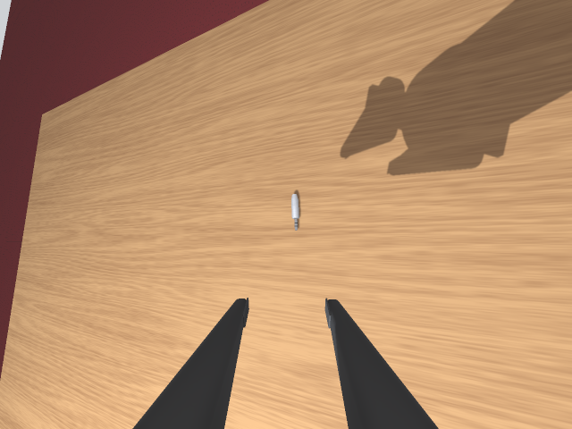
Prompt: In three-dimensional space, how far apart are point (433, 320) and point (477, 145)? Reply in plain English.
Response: ~160 millimetres

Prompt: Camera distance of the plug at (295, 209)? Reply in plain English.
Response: It's roughly 297 millimetres from the lens.

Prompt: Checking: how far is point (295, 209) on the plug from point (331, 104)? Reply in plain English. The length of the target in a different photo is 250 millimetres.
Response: The distance is about 130 millimetres.

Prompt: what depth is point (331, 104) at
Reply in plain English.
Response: The camera is 302 millimetres from point (331, 104).

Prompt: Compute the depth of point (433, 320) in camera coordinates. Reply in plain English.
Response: 228 millimetres.

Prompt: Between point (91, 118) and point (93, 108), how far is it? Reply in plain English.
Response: Around 23 millimetres.

